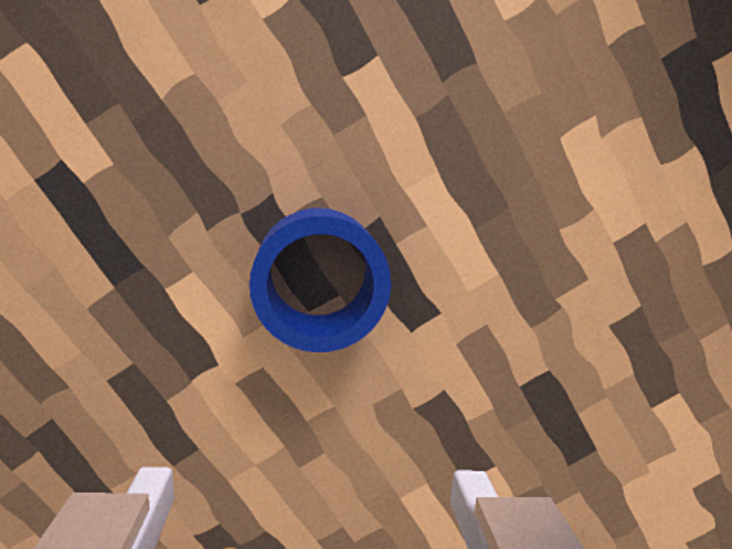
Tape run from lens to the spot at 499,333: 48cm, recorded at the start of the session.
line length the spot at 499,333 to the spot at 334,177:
21.8cm
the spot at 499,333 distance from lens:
48cm
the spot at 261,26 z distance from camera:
38.4cm
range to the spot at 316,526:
51cm
